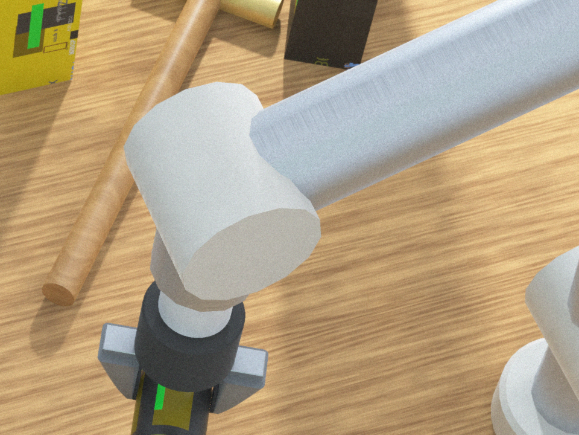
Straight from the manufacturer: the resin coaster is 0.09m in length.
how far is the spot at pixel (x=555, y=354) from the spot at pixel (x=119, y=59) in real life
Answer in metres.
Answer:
0.44m
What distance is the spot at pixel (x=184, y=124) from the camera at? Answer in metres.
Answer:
1.36m
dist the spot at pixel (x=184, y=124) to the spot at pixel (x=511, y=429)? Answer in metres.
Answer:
0.5m
